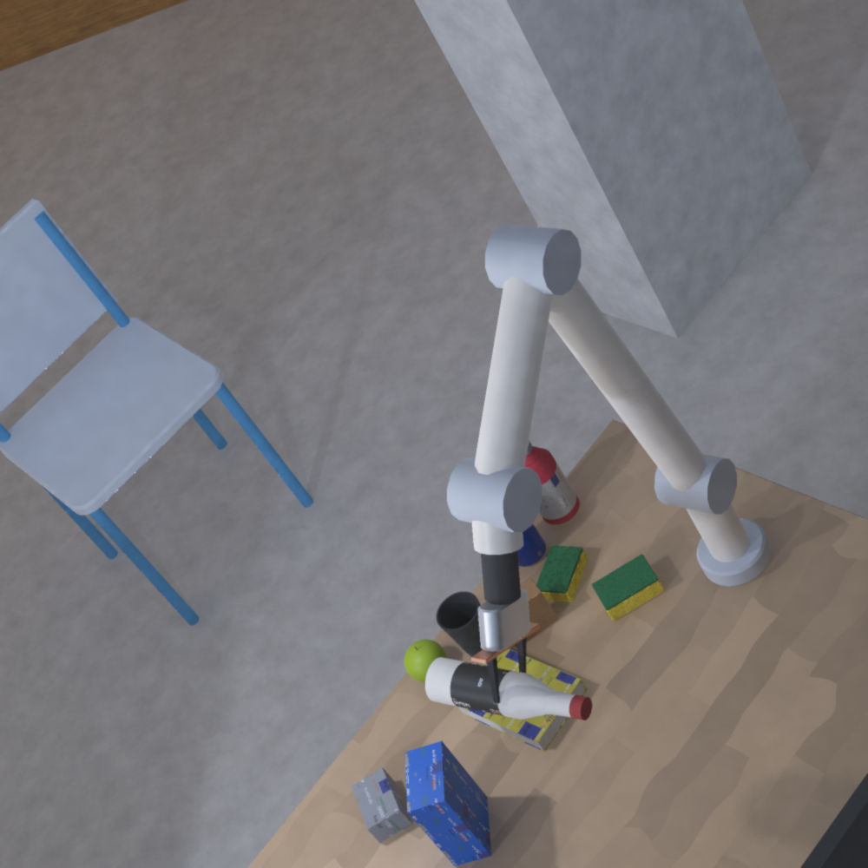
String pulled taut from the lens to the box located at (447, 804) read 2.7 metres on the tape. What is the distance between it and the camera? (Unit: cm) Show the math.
Depth = 270.0 cm, as given
No estimate is needed, so the answer is 270.0 cm.
